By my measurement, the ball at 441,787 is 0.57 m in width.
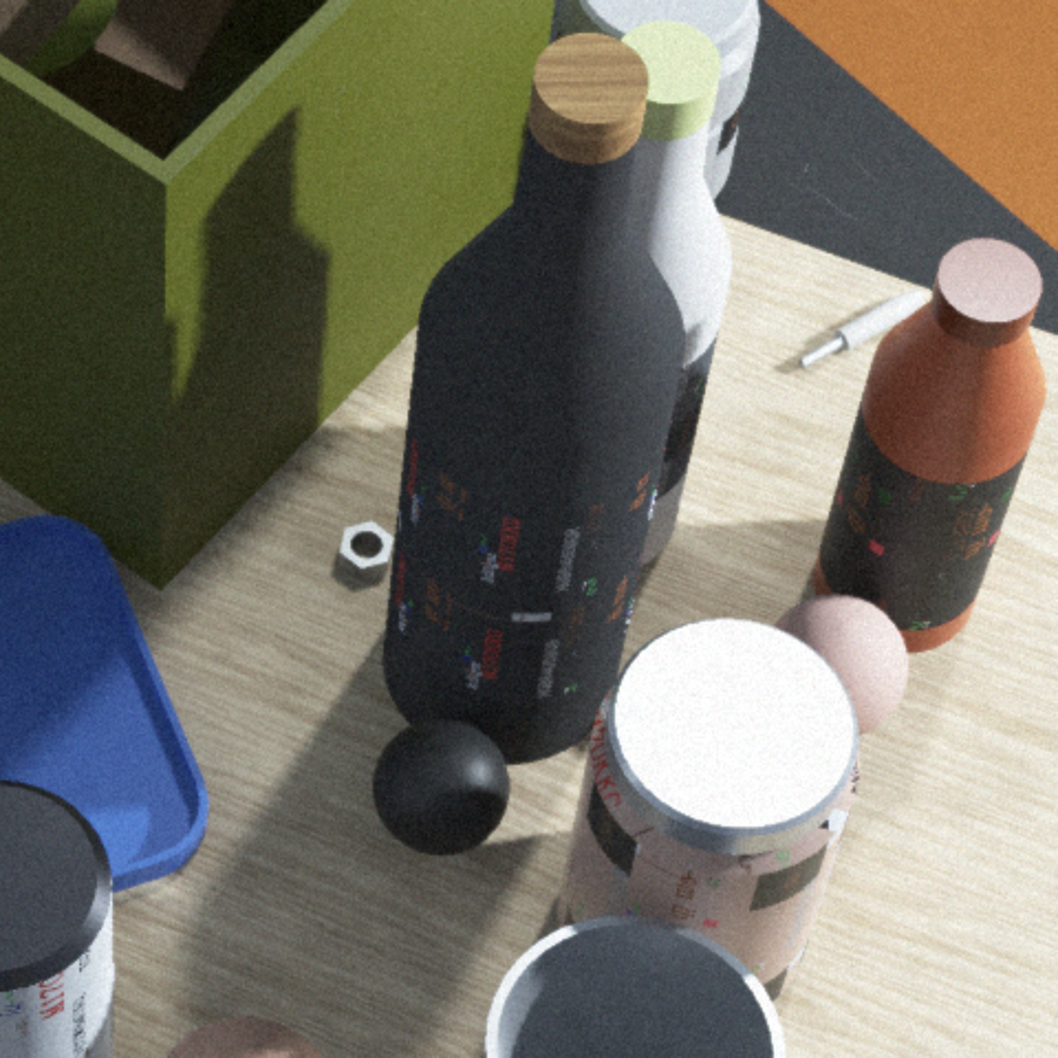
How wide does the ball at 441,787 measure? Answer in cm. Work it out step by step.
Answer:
0.57 m can't be right, so I'll go by the picture.
Distance ≈ 122.2 cm
Edges: (373, 786), (508, 786)
Size in pixels = 508 - 373 = 135 px
Focal length ≈ 3960 px
True size = distance · size in pixels / focal length = 122.2 · 135 / 3960 = 4.2 cm
